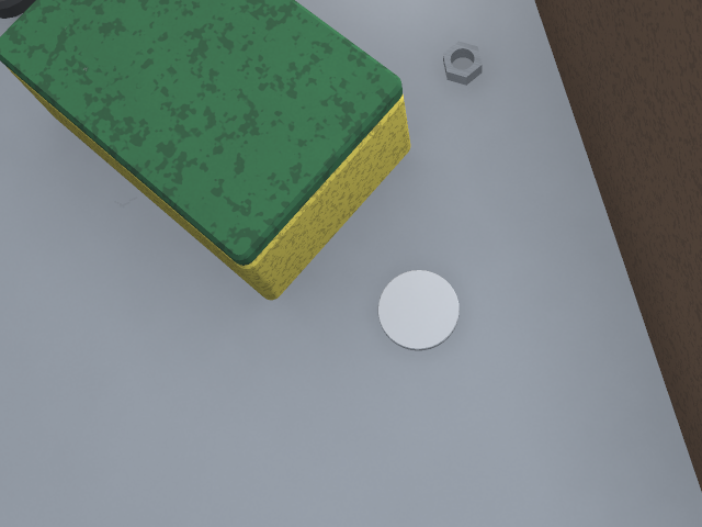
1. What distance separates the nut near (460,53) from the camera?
26.9 cm.
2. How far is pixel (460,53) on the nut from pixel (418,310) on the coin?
7.3 cm.
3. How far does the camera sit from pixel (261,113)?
23 cm.
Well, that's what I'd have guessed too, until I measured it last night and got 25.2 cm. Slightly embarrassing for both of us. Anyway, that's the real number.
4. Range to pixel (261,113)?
25.2 cm.
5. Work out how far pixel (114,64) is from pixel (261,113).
4.3 cm.
